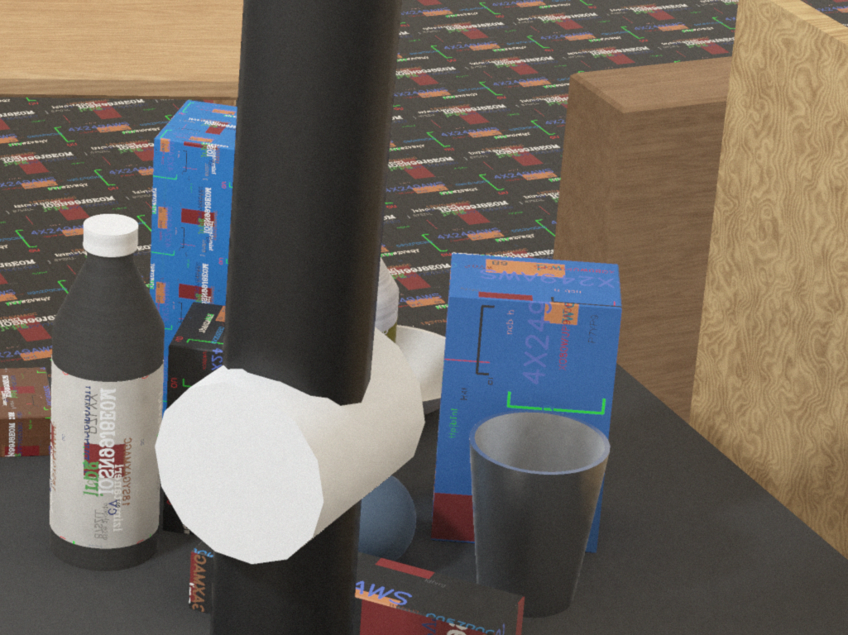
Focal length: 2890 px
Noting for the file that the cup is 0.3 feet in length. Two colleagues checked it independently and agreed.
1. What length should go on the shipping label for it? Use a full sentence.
The true length of the cup, not its pixel size, is 0.3 feet.
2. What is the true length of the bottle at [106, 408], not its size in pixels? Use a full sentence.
The overall length of the bottle at [106, 408] works out to 0.5 feet.
